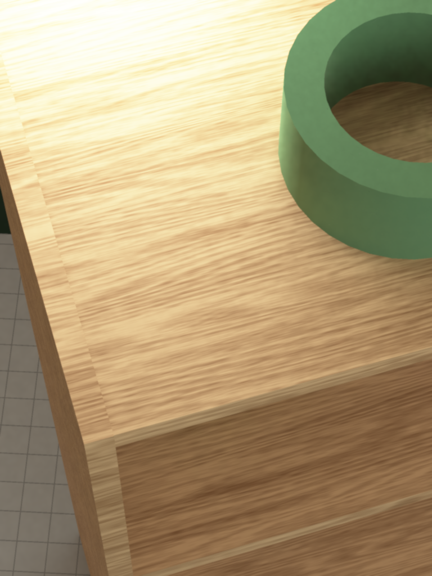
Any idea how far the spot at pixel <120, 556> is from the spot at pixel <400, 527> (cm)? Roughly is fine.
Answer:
29 cm
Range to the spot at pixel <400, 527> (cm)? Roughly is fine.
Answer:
93 cm
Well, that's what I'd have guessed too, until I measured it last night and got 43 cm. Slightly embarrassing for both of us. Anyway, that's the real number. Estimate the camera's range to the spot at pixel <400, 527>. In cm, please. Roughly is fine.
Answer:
43 cm
